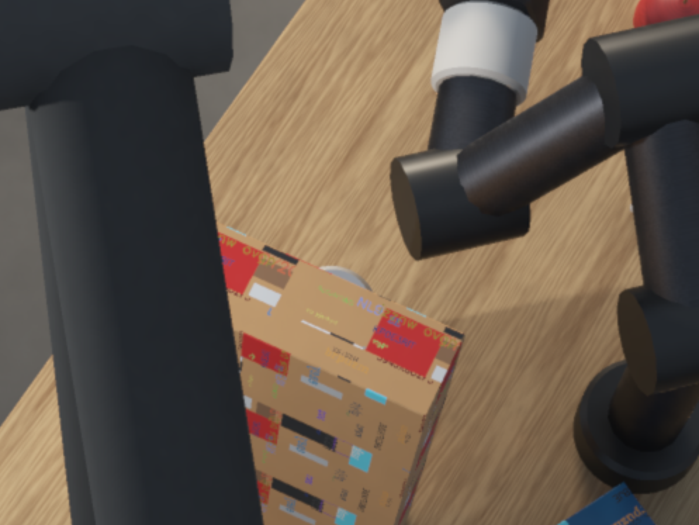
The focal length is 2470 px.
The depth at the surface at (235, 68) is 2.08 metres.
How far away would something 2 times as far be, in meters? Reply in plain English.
Going by the figure you gave, it's 4.16 metres.
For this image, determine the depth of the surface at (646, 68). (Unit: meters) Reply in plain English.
Relative to the camera, the surface at (646, 68) sits at a depth of 1.16 metres.
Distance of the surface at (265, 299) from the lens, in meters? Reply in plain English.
Seen from the camera, the surface at (265, 299) lies at a depth of 1.1 metres.
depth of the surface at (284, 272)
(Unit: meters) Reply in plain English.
The z-distance from the camera to the surface at (284, 272) is 1.1 metres.
